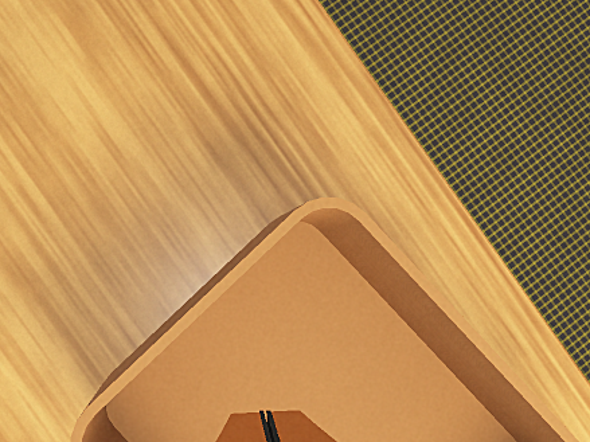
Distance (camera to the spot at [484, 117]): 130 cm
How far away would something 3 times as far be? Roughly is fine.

390 cm

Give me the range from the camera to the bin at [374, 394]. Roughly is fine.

36 cm

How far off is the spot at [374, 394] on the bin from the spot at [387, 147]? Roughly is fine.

16 cm

